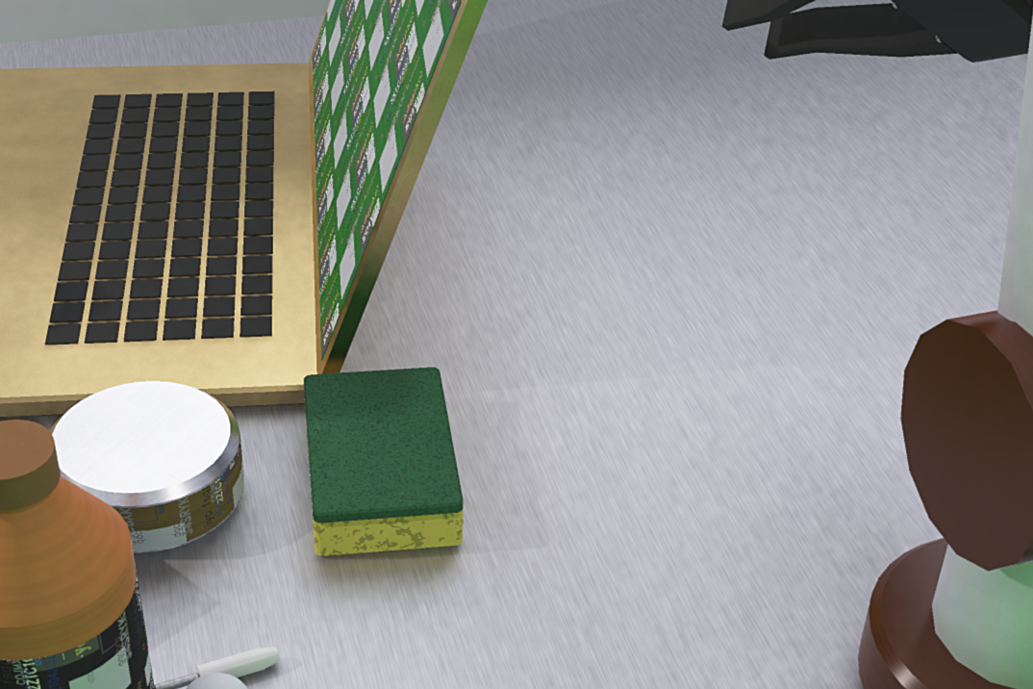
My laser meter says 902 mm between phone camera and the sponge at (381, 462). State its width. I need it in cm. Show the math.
Depth ≈ 90.2 cm (given)
Edges: (309, 465), (453, 455)
Size in the image = √((453 - 309)² + (465 - 455)²) = 144 px
Focal length ≈ 1600 px
Physical size = depth × size in the image / focal length = 90.2 × 144 / 1600 = 8.1 cm
